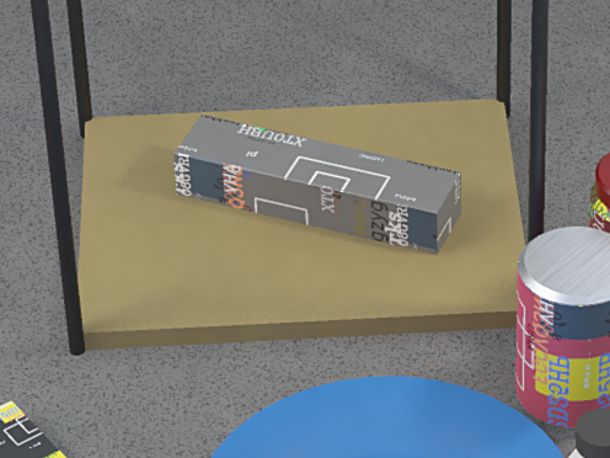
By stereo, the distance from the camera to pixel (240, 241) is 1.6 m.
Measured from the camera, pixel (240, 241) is 1.6 m away.
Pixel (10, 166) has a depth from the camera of 1.68 m.
